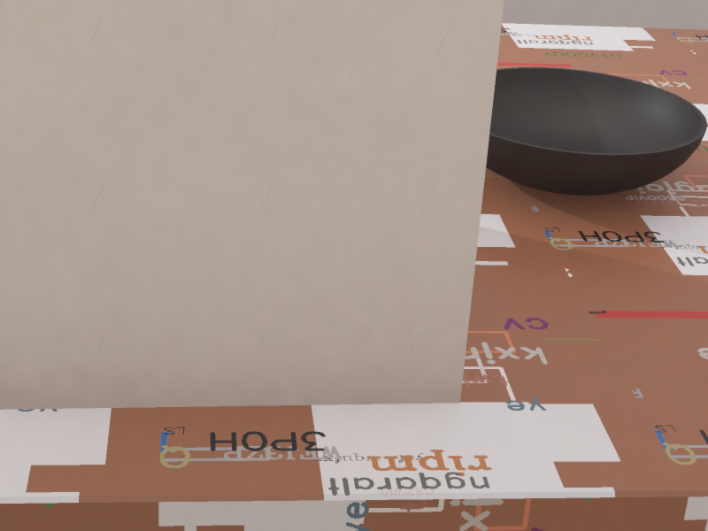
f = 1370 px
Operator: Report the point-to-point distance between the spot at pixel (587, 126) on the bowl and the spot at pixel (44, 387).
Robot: 526 millimeters
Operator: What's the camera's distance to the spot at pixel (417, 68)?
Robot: 606 millimeters
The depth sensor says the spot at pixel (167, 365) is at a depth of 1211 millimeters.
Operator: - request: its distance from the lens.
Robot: 1211 millimeters
